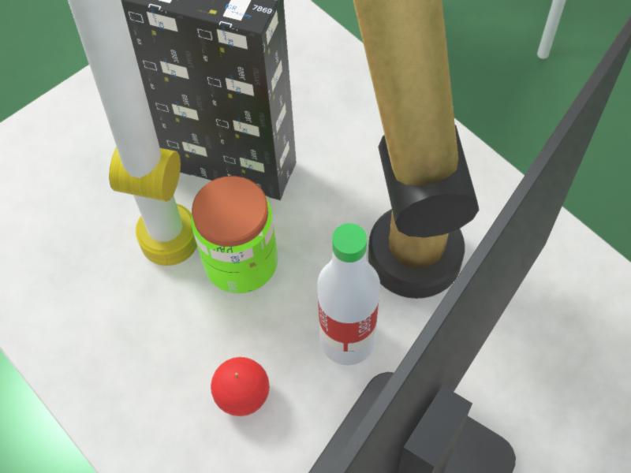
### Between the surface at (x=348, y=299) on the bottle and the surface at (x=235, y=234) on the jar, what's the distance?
The Euclidean distance from the surface at (x=348, y=299) on the bottle to the surface at (x=235, y=234) on the jar measures 5.7 inches.

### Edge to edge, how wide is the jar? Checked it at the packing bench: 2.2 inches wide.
The true width of the jar is 2.2 inches.

